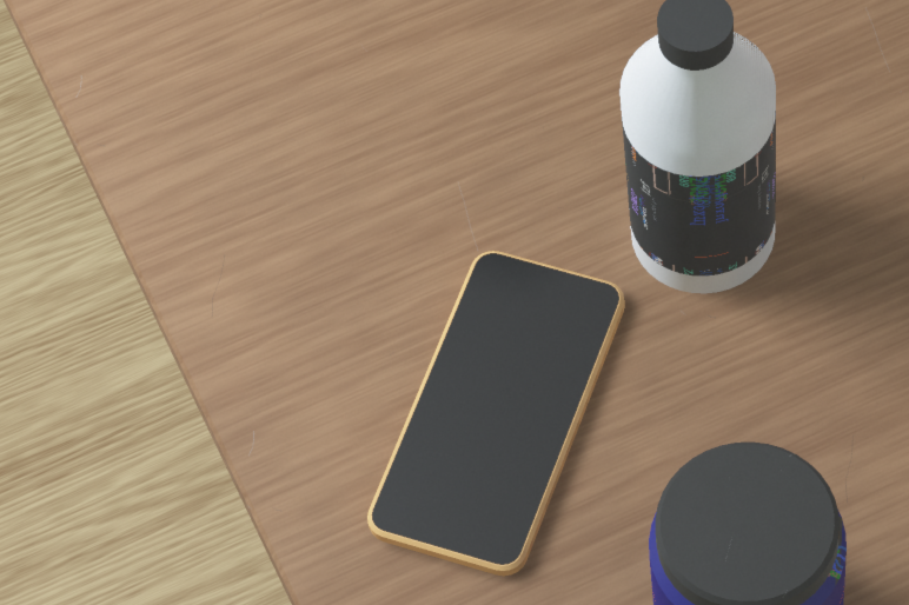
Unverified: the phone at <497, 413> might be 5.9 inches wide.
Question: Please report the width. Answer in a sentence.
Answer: It measures about 2.8 inches.

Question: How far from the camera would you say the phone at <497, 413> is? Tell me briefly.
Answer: Somewhere near 49.5 inches.

